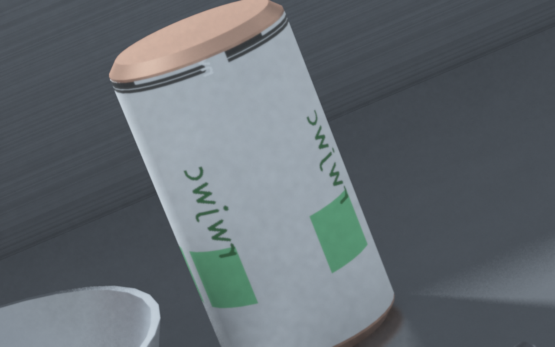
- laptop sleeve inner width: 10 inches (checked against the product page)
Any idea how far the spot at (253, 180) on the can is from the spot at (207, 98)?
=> 1.3 inches
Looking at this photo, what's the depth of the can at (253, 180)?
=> 27.3 inches
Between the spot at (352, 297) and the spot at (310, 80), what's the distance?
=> 3.1 inches
